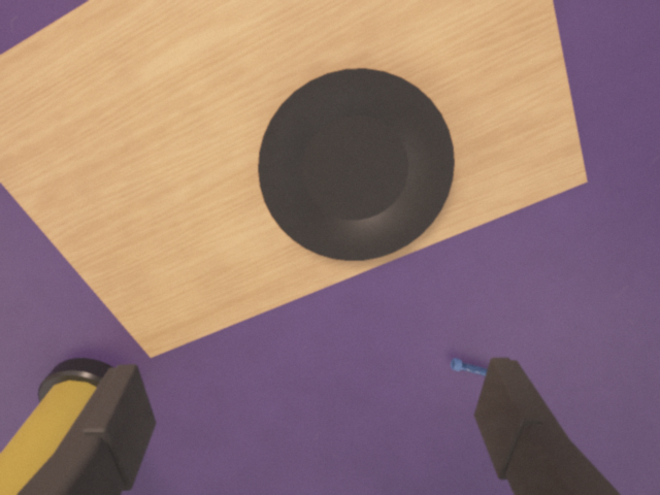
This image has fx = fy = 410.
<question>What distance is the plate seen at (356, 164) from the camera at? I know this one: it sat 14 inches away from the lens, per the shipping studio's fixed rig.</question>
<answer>14 inches</answer>
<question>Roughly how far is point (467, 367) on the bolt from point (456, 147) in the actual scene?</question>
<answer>9.7 inches</answer>
